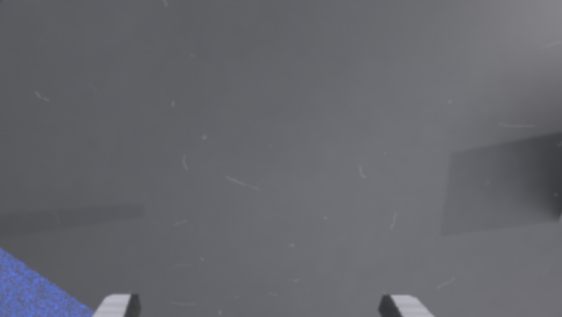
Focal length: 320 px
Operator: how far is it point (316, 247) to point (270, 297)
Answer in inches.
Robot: ~1.9 inches
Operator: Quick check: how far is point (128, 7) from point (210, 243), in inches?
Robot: ~4.7 inches
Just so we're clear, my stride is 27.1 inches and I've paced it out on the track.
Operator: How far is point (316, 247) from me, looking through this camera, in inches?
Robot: ~7.2 inches
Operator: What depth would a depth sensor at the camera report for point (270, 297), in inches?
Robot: ~7.7 inches
